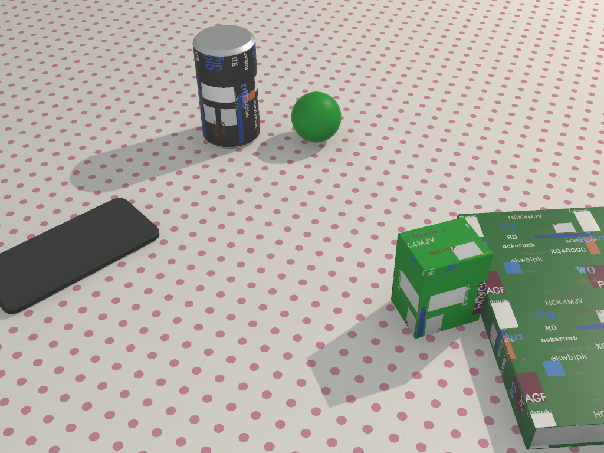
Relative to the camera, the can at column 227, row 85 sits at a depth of 77.7cm.
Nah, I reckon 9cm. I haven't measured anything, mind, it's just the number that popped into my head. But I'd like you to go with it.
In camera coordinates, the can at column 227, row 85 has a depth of 77.7cm.
